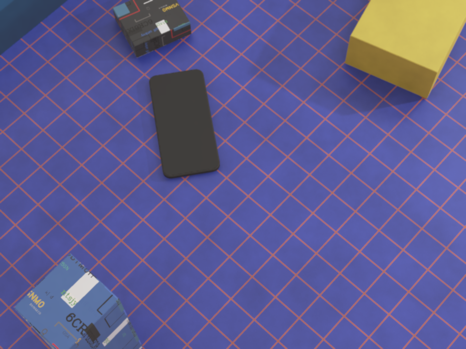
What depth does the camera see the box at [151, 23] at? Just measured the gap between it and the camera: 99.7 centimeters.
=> 99.7 centimeters
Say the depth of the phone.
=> 96 centimeters
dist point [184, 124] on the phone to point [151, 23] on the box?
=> 13.6 centimeters
